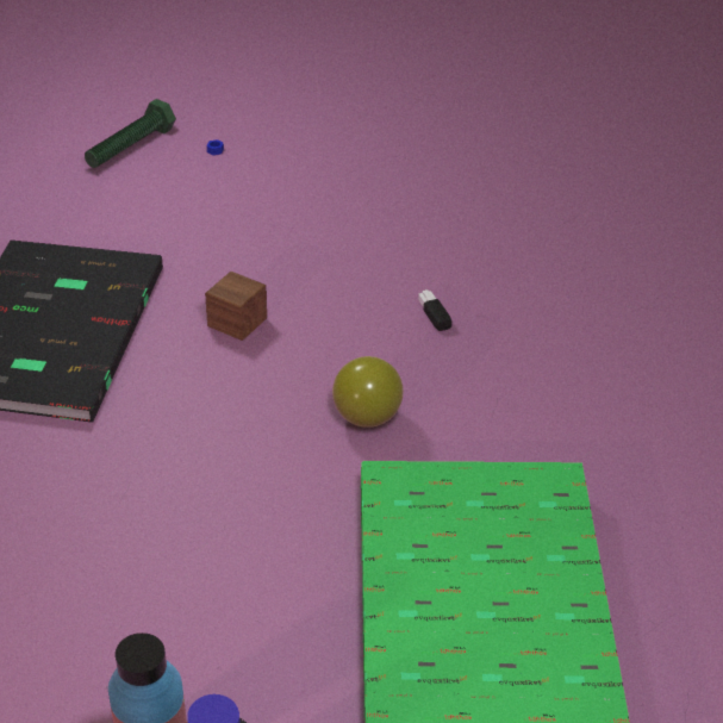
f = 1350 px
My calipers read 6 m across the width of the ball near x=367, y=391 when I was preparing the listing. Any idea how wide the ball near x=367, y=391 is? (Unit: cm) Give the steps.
6 m can't be right, so I'll go by the picture.
Distance from the camera ≈ 106.4 cm
Edge pixels: (332, 391), (403, 391)
Size in the image = 403 - 332 = 71 px
Actual size = distance from the camera · size in the image / focal length = 106.4 · 71 / 1350 = 5.6 cm
